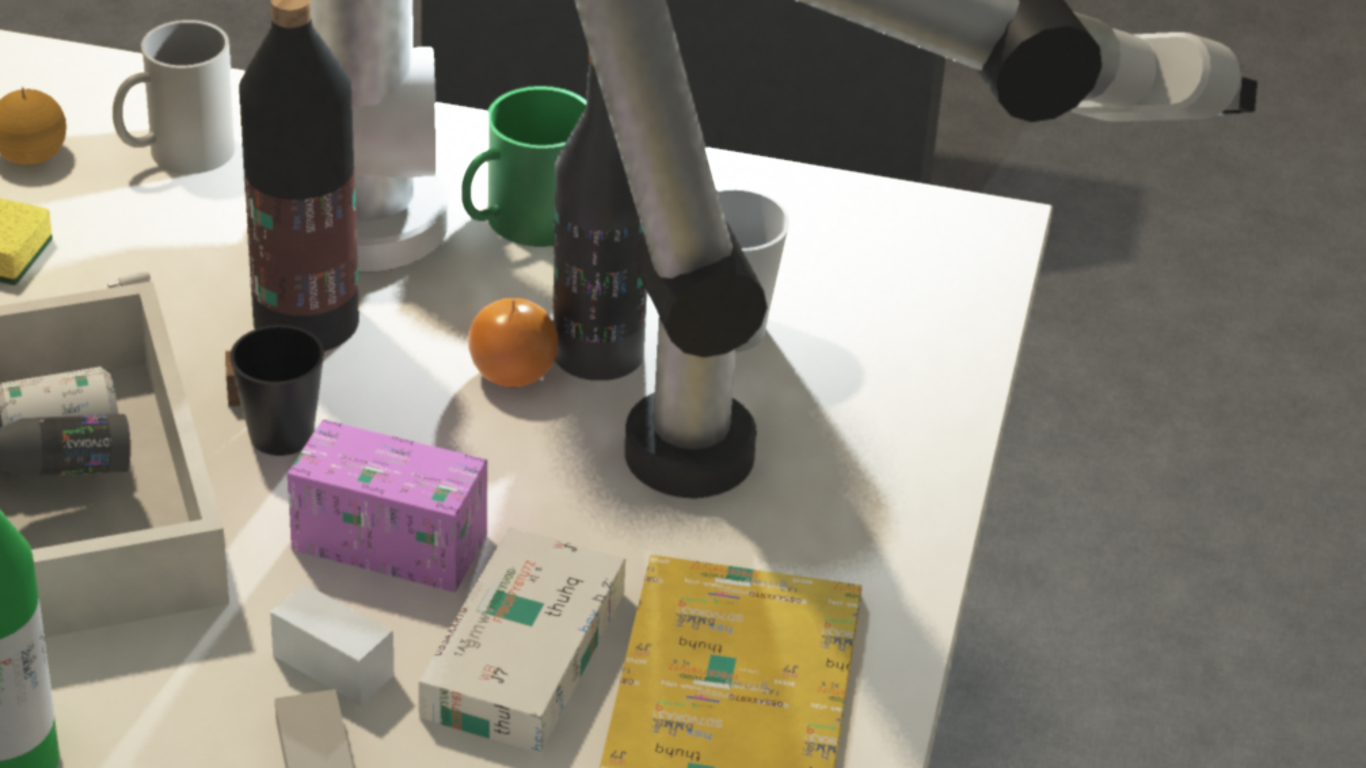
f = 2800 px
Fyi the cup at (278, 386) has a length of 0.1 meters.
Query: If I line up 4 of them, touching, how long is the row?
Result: 0.4 meters
